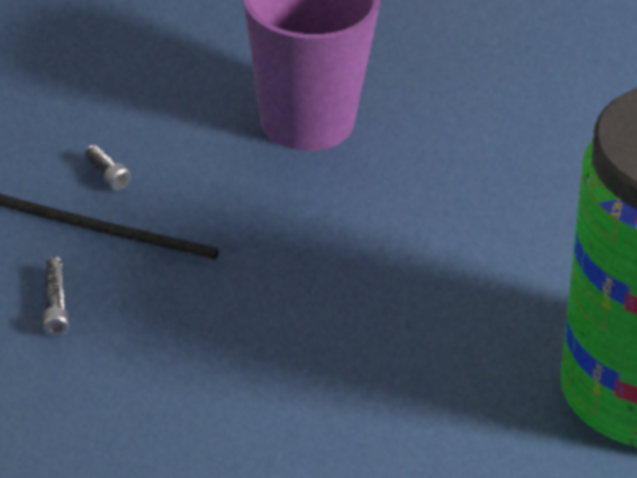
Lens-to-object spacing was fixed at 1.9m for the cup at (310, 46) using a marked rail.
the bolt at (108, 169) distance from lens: 1.92m
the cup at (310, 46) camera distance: 1.9m
